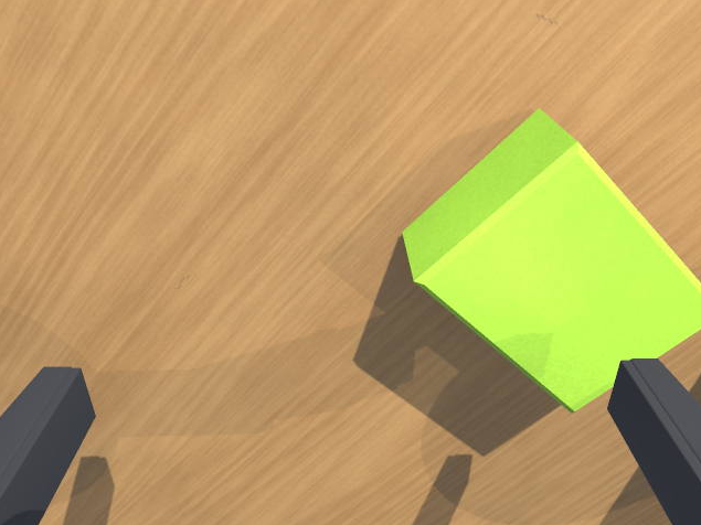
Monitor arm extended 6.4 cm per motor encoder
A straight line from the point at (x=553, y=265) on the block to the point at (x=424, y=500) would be 10.2 cm long.
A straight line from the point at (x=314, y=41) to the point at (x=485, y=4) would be 3.2 cm long.
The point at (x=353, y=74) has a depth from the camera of 11.1 cm.
